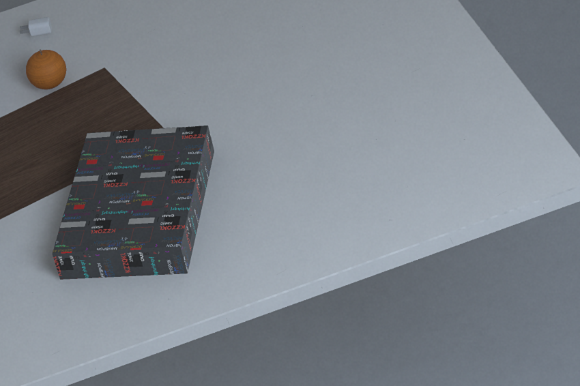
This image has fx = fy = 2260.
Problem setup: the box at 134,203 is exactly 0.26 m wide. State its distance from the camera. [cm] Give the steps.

Actual span ≈ 26.0 cm (given)
Edges: (66, 205), (204, 199)
Apparent span = √((204 − 66)² + (205 − 199)²) = 138 px
Depth = focal length × actual span / apparent span = 2260 × 26.0 / 138 = 425.8 cm
